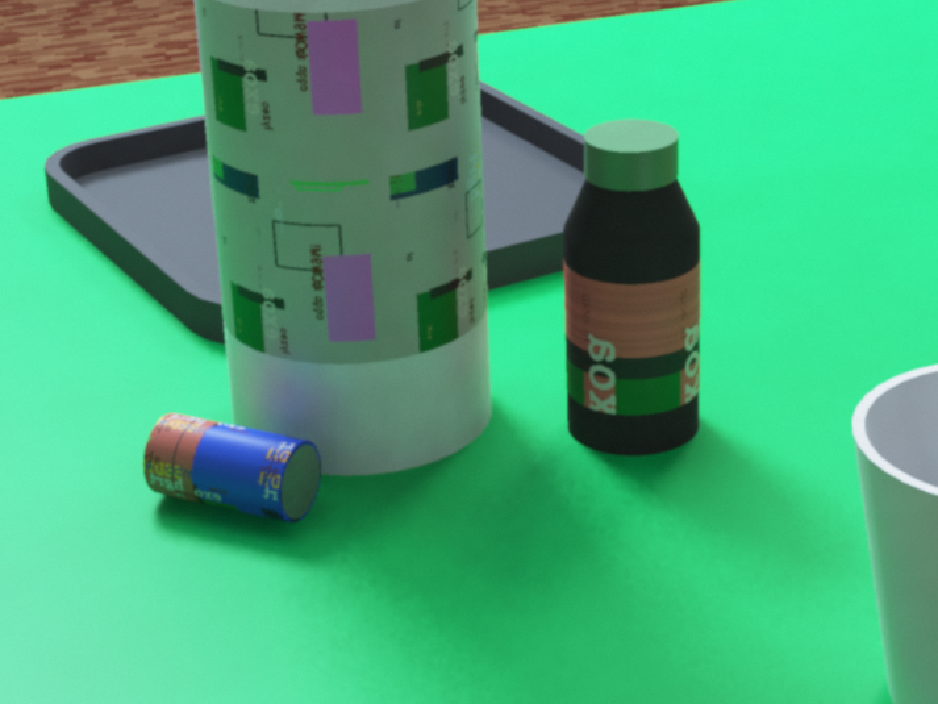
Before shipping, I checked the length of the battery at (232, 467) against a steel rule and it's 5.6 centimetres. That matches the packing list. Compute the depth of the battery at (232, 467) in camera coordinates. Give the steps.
Physical size ≈ 5.6 cm (your figure)
Opposite edges: (144, 449), (318, 485)
Size in the image = sqrt((318 - 144)^2 + (485 - 449)^2) = 178 px
Focal length ≈ 2290 px
Distance = focal length * physical size / size in the image = 2290 * 5.6 / 178 = 72.0 cm
